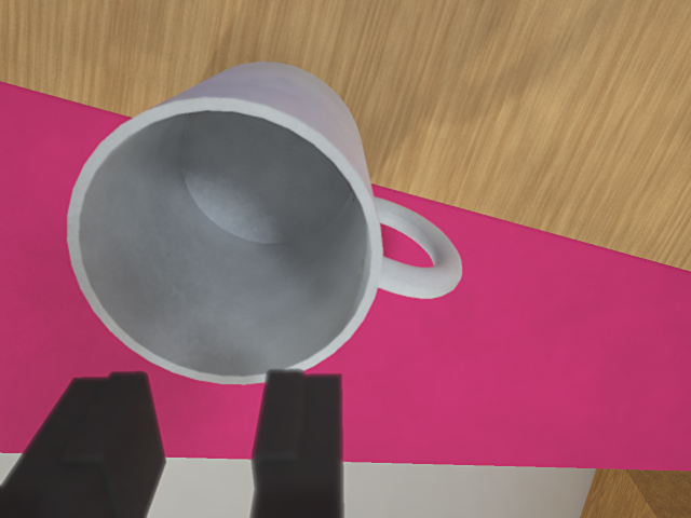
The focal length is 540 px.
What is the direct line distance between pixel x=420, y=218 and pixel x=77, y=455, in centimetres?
16.4
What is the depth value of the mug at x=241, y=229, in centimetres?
25.2
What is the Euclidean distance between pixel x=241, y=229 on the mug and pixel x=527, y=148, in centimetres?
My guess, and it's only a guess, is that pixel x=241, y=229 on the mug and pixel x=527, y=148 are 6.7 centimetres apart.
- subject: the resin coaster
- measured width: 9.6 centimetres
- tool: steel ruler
13.6
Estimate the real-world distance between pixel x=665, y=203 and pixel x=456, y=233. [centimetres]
9.9
